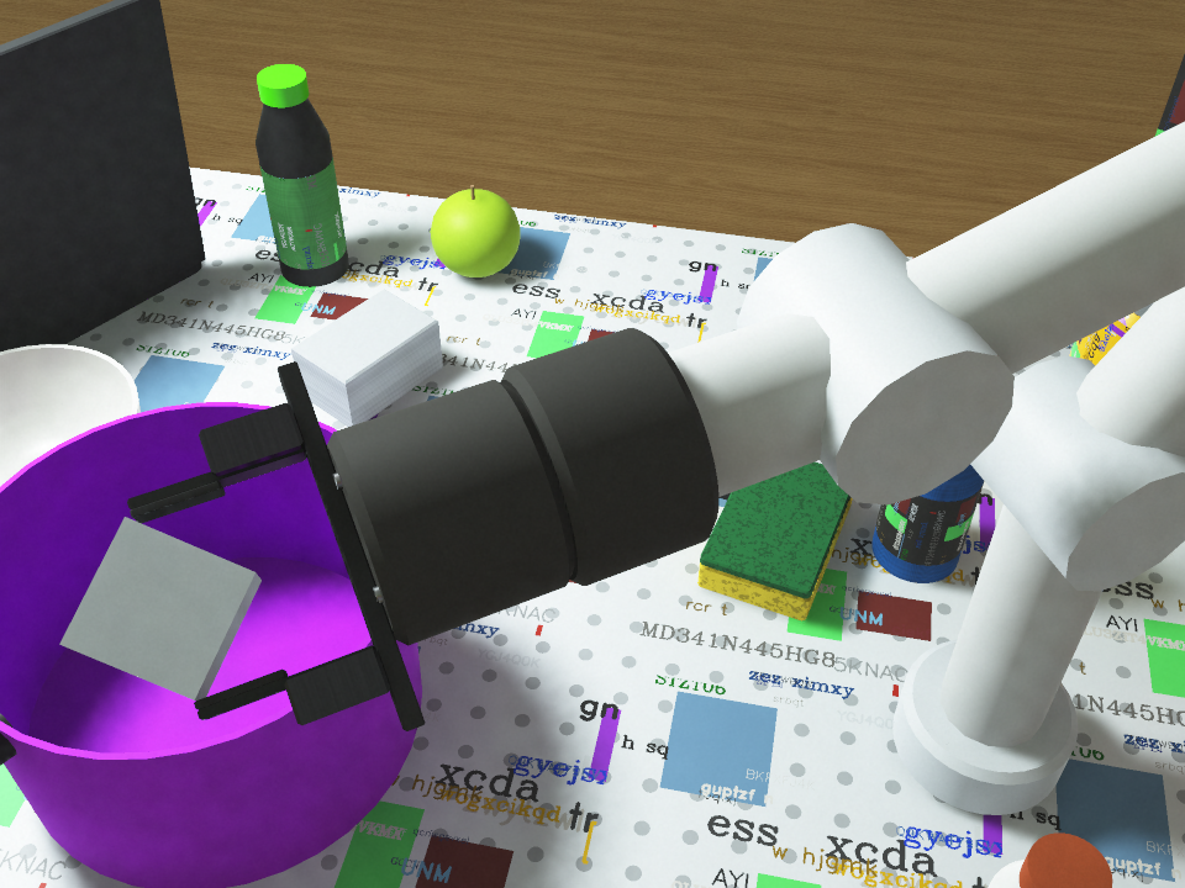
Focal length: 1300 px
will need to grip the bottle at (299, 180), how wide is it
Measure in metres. ~0.045 m
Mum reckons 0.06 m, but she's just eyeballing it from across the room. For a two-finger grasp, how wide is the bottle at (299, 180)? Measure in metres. ~0.045 m
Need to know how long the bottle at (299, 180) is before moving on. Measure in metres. ~0.15 m
